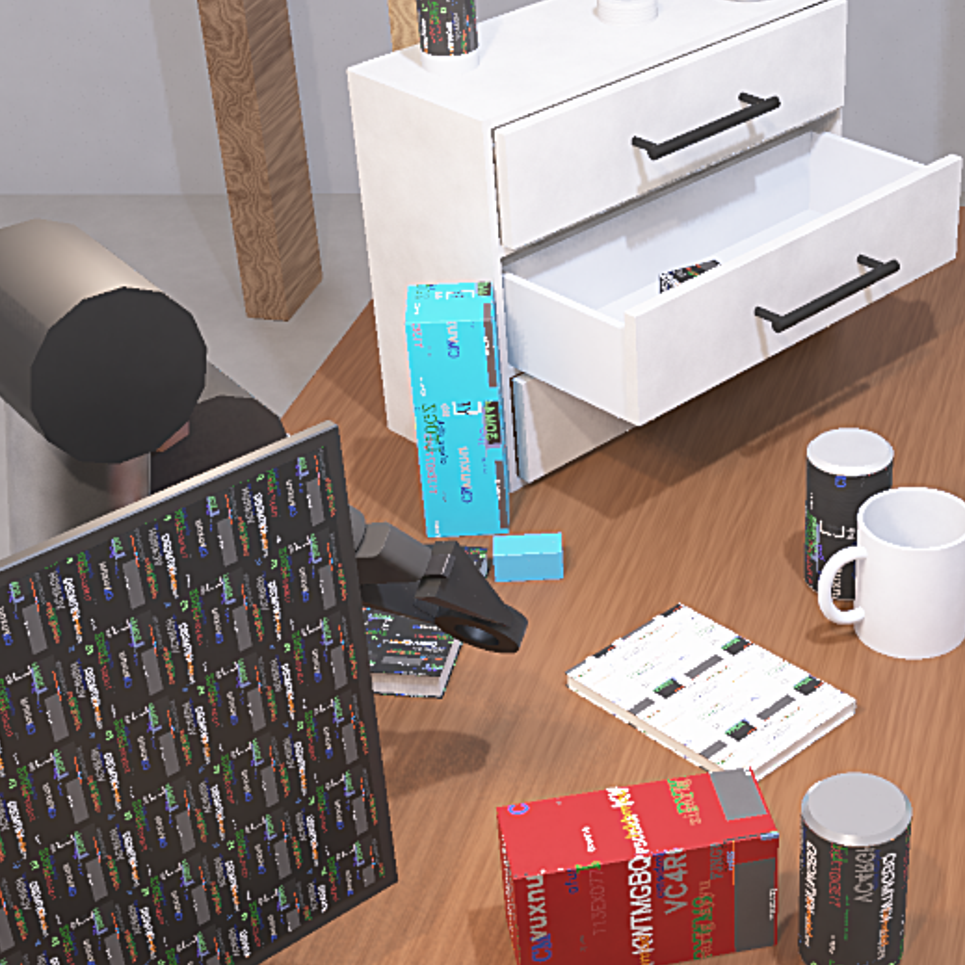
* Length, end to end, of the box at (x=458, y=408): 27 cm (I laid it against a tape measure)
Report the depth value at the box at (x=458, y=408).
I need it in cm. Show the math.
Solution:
Real size: about 27.0 cm (given)
Edge pixels: (447, 286), (466, 534)
Size in the image = sqrt((466 - 447)^2 + (534 - 286)^2) = 249 px
Focal length: about 2050 px
Distance from the camera = focal length * real size / size in the image = 2050 * 27.0 / 249 = 222.3 cm
